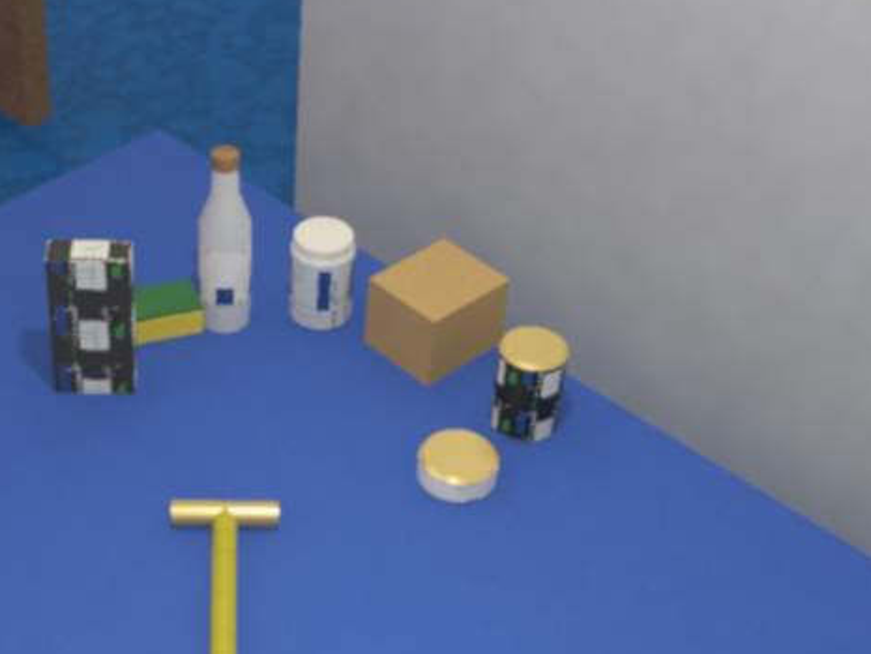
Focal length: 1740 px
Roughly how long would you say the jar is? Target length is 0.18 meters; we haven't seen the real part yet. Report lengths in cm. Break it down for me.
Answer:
Depth ≈ 203.8 cm
Edges: (320, 329), (324, 218)
Span in pixels = √((324 − 320)² + (329 − 218)²) = 111 px
Real span = depth × span in pixels / focal length = 203.8 × 111 / 1740 = 13.0 cm
